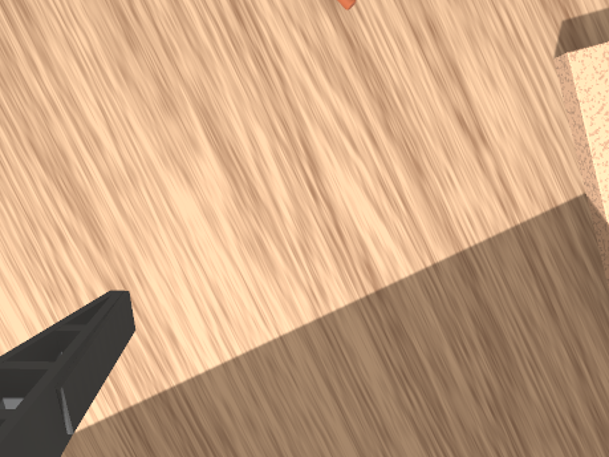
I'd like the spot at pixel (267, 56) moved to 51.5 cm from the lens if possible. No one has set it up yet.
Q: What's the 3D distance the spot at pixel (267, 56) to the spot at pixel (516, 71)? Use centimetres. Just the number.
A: 17.6
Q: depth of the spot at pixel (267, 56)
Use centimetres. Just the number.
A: 35.8
